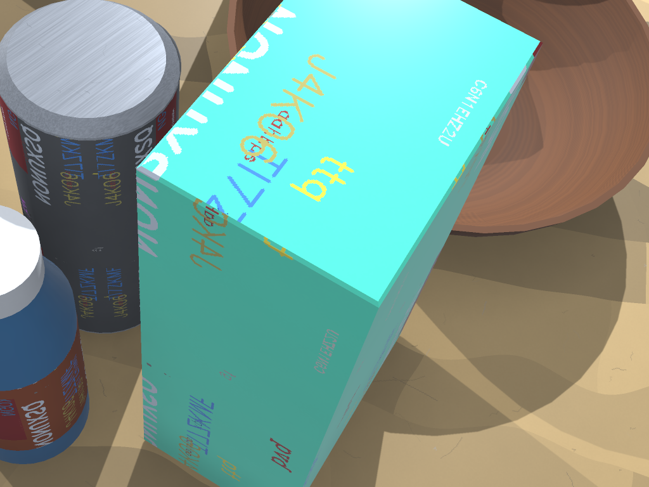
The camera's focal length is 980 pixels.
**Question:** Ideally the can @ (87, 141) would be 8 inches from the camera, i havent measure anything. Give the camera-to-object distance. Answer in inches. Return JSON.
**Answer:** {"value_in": 10.8}

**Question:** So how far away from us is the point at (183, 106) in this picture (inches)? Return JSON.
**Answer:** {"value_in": 17.6}

